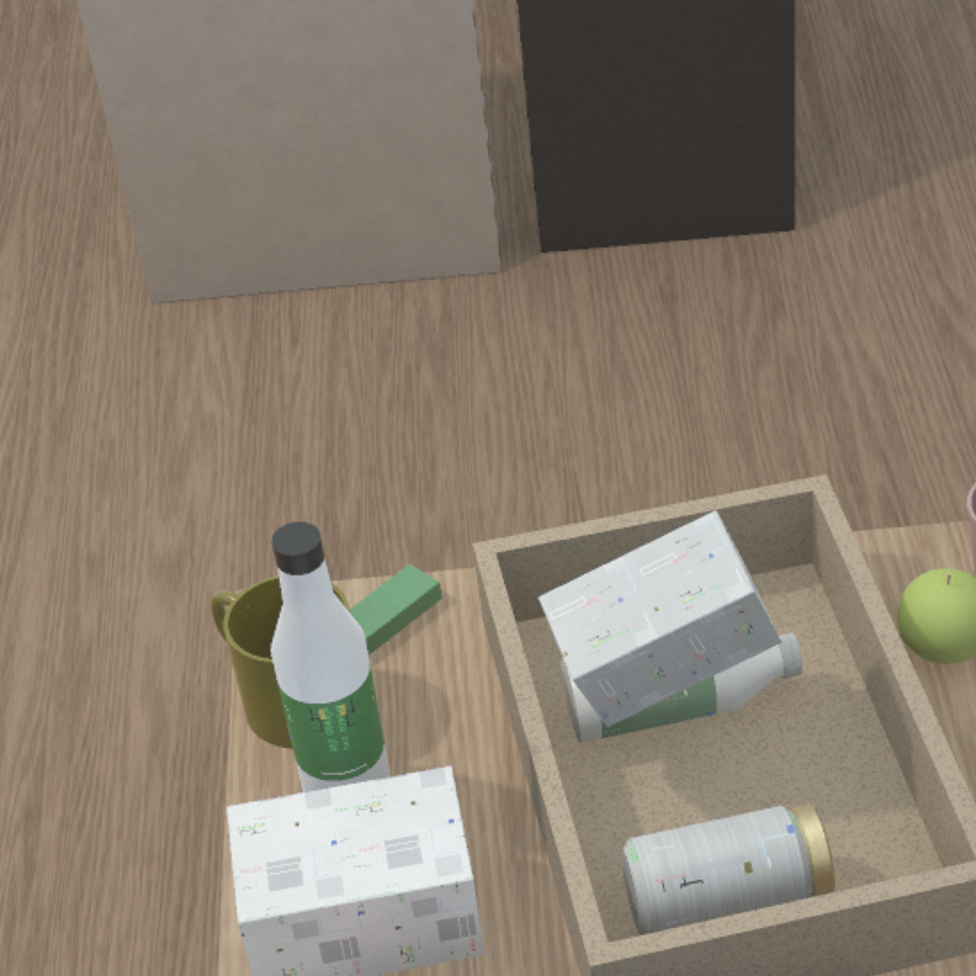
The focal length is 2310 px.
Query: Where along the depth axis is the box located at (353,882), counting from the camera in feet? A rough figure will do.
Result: 5
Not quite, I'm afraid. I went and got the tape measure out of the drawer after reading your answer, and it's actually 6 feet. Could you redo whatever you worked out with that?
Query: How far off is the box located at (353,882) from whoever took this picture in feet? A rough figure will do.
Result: 6
